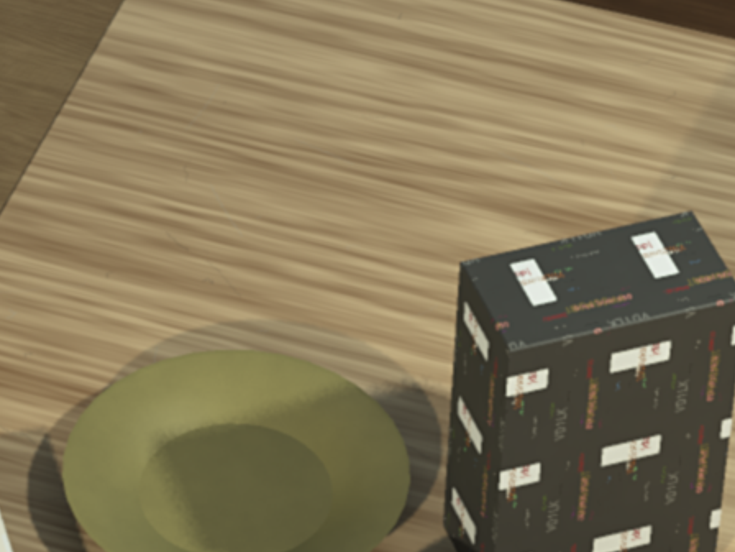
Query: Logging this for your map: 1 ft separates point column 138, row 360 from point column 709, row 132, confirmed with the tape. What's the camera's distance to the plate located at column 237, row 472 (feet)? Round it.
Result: 7 ft.
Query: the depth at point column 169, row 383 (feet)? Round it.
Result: It's 7 ft away.
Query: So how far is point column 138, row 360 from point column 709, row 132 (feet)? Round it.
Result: I get 1 ft.
